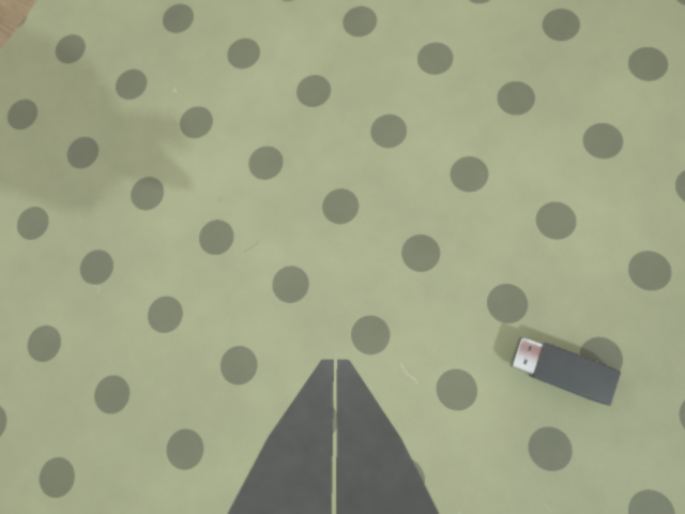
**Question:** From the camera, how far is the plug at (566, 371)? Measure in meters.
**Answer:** 0.22 m

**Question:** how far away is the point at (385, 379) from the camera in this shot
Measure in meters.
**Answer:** 0.237 m

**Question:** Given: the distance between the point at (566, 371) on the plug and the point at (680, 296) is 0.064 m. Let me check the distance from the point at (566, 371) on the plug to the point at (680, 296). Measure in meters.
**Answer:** 0.064 m

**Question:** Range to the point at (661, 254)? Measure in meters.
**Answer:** 0.227 m

